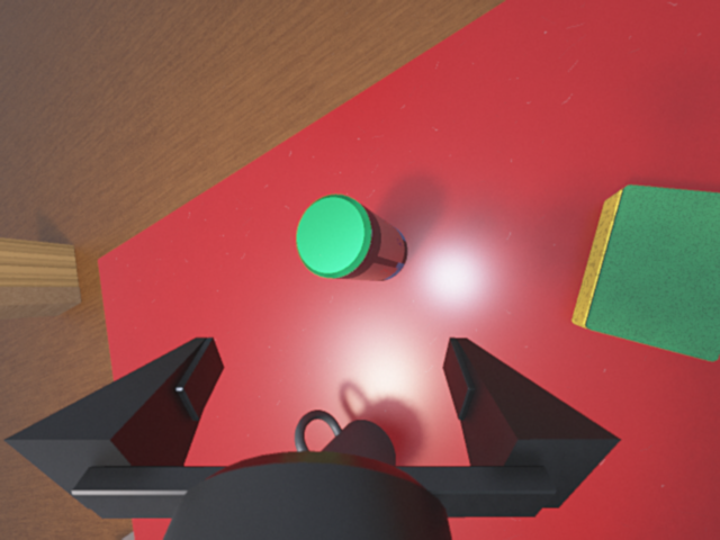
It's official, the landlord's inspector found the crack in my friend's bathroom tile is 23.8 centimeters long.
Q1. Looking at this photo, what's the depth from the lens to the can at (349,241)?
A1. 21.1 centimeters

